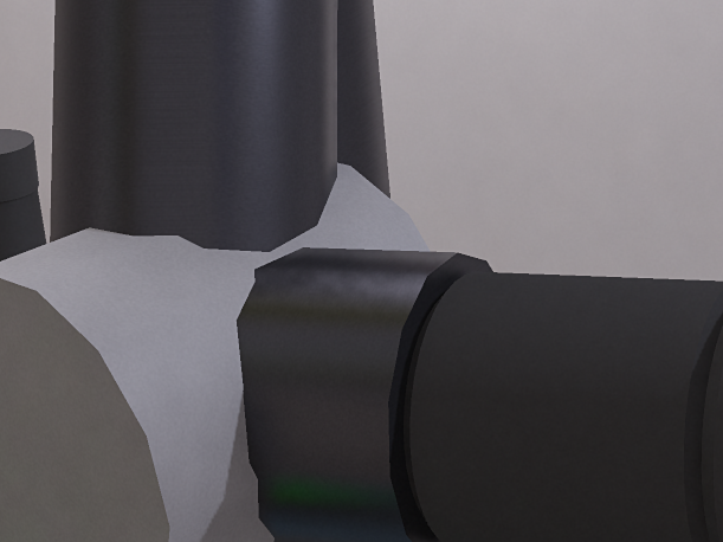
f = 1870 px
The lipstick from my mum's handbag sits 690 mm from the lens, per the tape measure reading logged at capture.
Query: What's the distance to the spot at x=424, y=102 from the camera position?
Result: 894 mm or so.
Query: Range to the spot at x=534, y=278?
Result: The camera is 391 mm from the spot at x=534, y=278.
